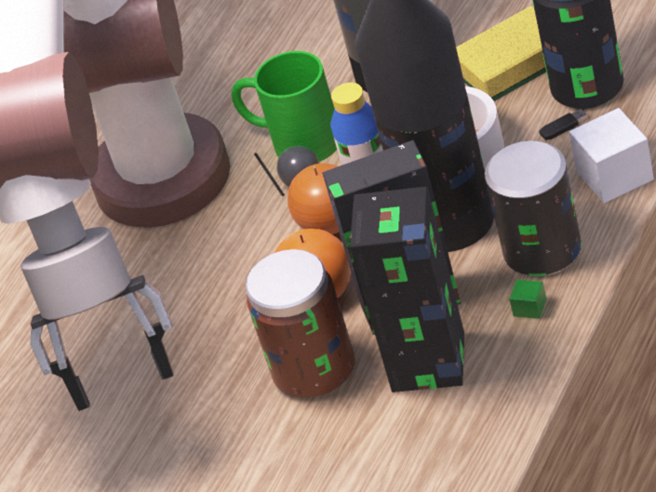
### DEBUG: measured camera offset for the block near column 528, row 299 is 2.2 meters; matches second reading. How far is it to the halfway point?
1.1 meters

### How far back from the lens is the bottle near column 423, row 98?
~2.17 meters

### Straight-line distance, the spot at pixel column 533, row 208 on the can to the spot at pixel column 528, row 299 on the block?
~0.08 meters

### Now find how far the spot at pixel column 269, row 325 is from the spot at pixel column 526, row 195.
~0.26 meters

